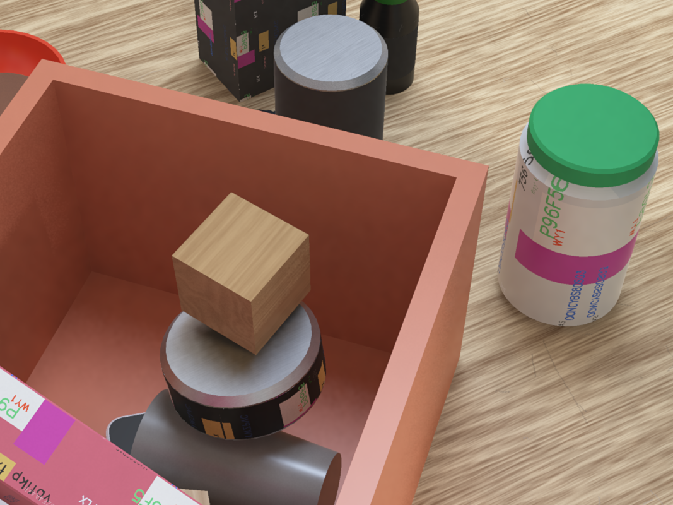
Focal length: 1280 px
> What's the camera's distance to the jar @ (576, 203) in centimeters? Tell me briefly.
Looks like 73 centimetres.
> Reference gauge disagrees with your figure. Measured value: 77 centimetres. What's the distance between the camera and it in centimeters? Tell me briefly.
77 centimetres, going by the figure you gave.
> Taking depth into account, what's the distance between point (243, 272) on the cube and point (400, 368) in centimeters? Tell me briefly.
It comes to 10 centimetres.
